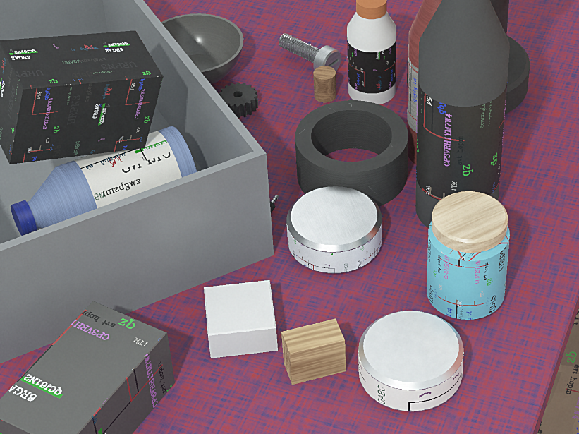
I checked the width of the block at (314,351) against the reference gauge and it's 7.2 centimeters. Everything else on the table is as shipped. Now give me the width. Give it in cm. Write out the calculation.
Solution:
Physical size ≈ 7.2 cm (your figure)
Answer: 7.2 cm
